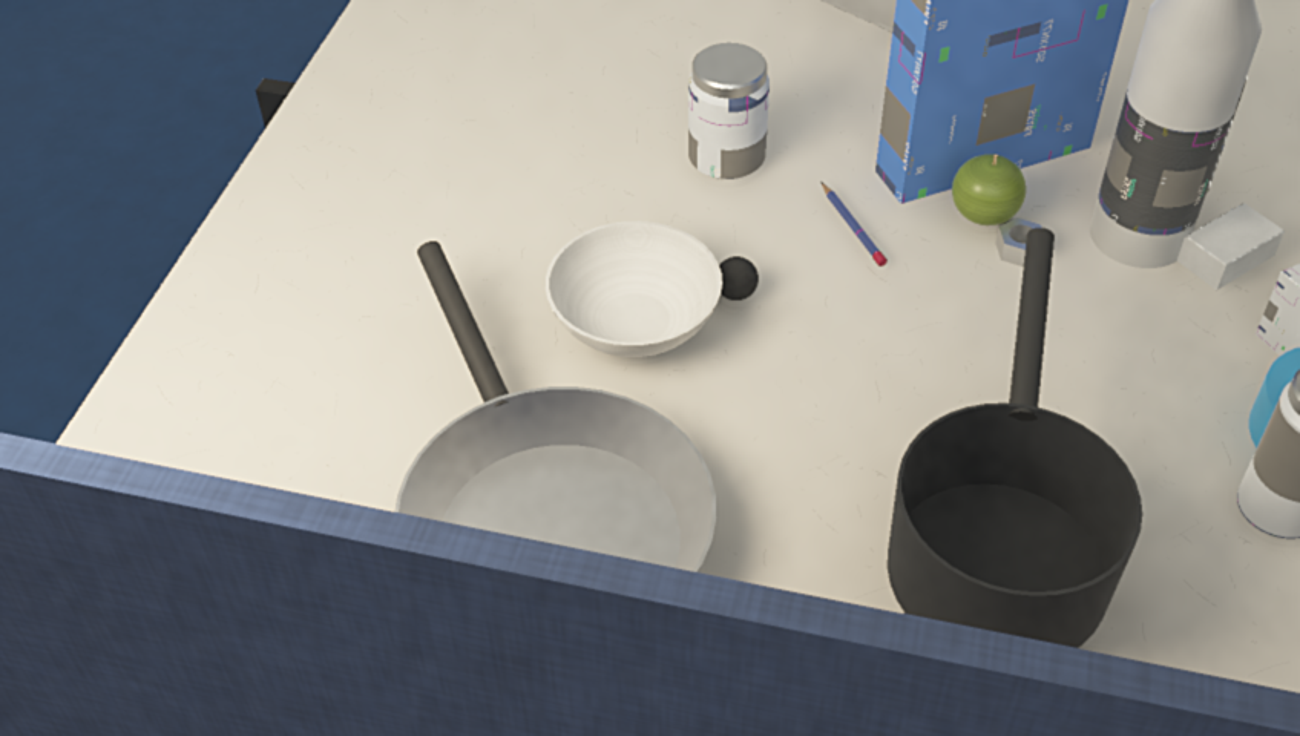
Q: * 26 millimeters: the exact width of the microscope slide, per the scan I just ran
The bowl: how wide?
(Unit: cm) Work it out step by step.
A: Distance from the camera ≈ 127.5 cm
Opposite edges: (546, 289), (719, 289)
Size in the image = 719 - 546 = 173 px
Focal length ≈ 1490 px
True size = distance from the camera × size in the image / focal length = 127.5 × 173 / 1490 = 14.8 cm
